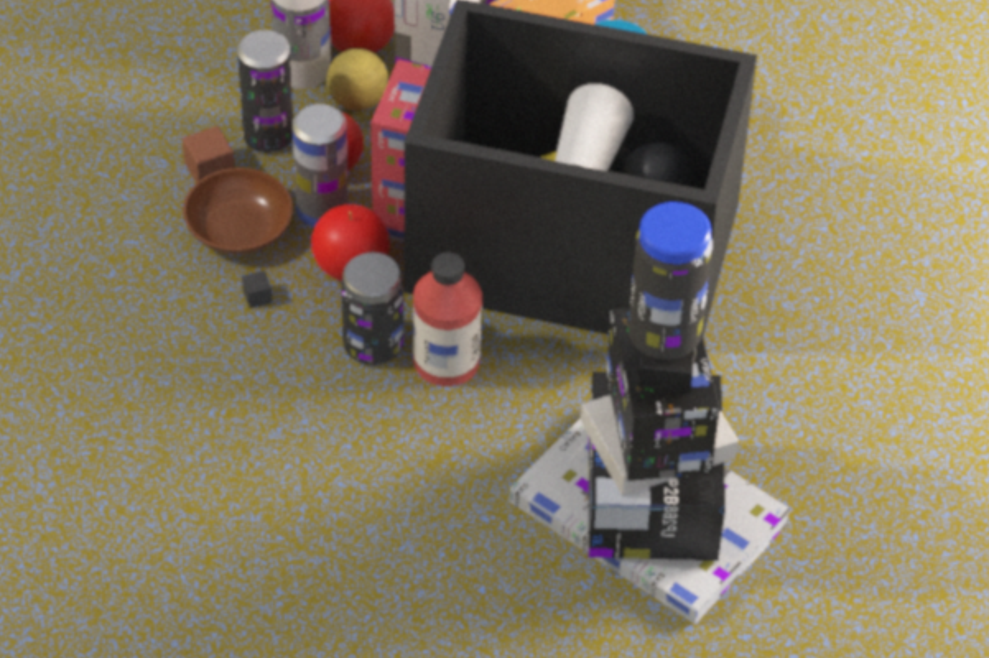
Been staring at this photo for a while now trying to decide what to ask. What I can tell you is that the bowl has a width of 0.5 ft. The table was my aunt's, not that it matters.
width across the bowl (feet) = 0.5
